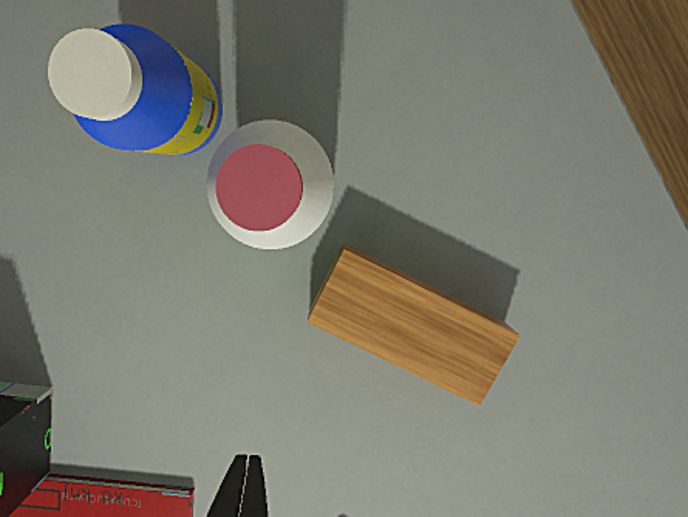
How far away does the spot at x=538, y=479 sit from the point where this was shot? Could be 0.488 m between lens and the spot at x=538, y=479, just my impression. About 0.395 m.
